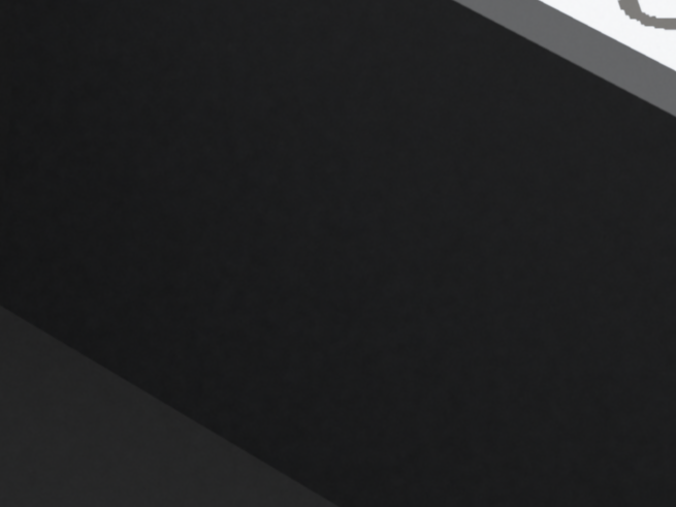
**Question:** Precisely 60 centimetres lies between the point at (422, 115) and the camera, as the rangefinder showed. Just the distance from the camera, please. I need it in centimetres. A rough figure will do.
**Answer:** 60 centimetres from the camera.

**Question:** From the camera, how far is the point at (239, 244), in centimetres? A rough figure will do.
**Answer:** 64 centimetres from the camera.

